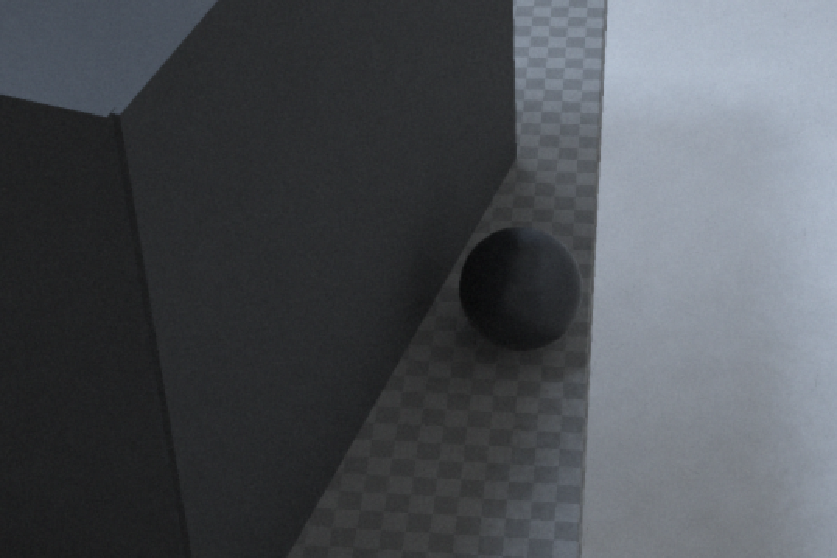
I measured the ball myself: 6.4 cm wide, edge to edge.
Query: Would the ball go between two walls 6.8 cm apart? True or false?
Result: true
